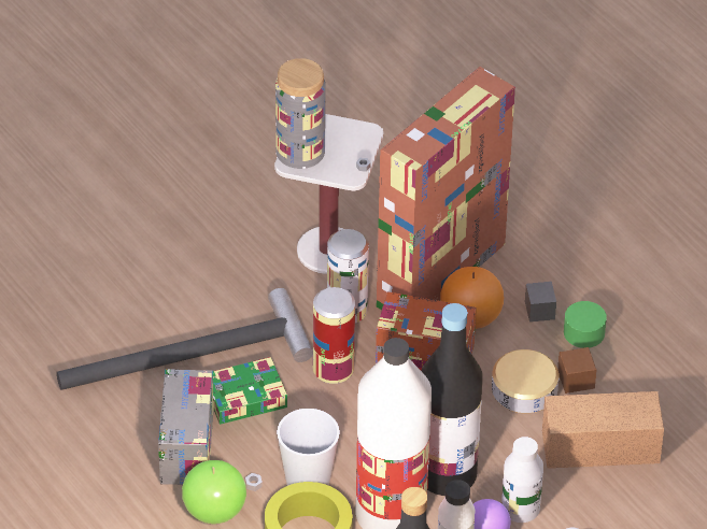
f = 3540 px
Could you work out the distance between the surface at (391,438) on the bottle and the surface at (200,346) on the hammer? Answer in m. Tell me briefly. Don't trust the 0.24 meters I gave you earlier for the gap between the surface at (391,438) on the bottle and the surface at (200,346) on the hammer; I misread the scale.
approx 0.42 meters

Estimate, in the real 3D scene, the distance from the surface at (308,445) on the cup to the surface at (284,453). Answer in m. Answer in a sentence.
I'd say 0.07 meters.

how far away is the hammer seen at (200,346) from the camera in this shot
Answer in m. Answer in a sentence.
It's roughly 4.56 meters from the lens.

